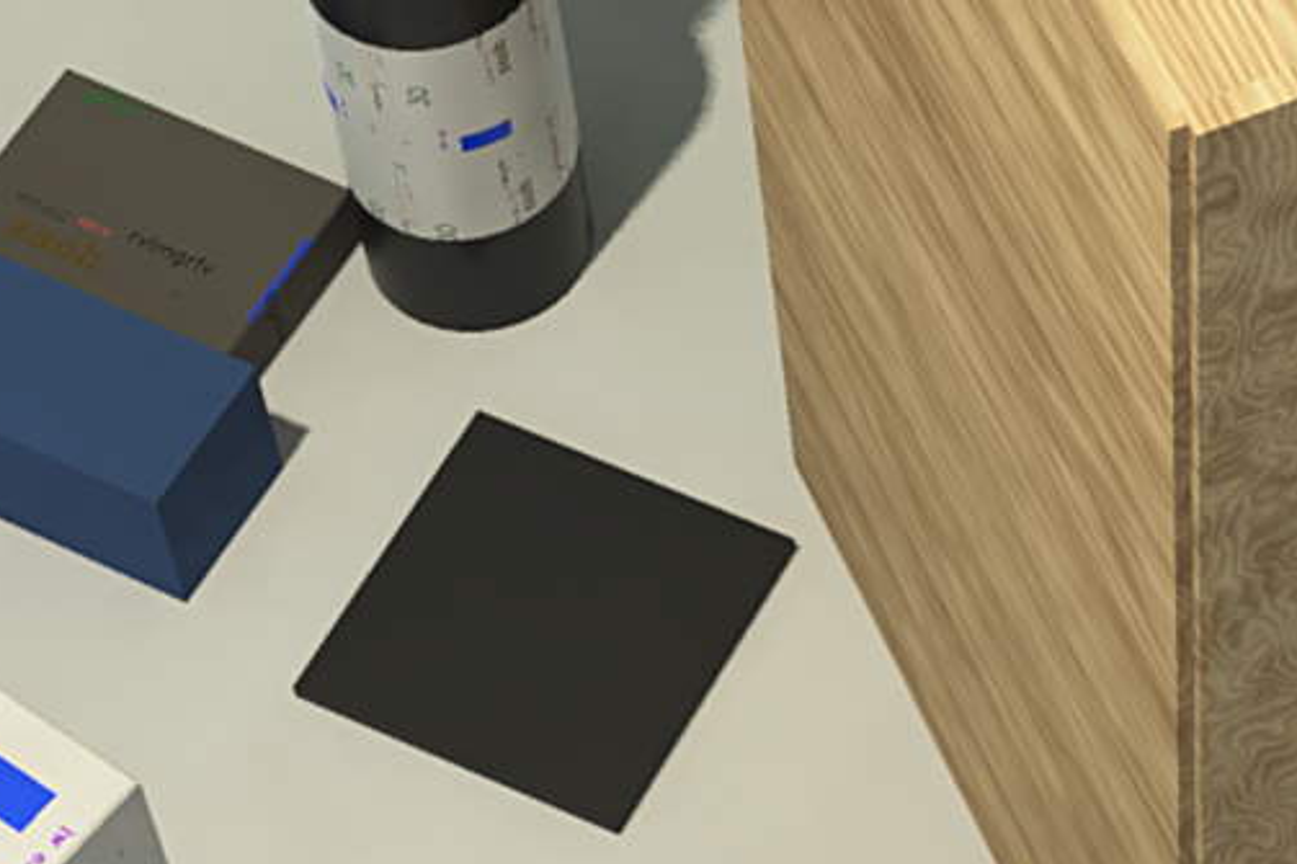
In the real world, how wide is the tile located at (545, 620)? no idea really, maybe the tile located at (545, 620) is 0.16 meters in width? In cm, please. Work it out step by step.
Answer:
Depth ≈ 128.0 cm
Edge pixels: (386, 549), (708, 688)
Size in the image = sqrt((708 - 386)^2 + (688 - 549)^2) = 351 px
Focal length ≈ 5180 px
Real size = depth * size in the image / focal length = 128.0 * 351 / 5180 = 8.7 cm
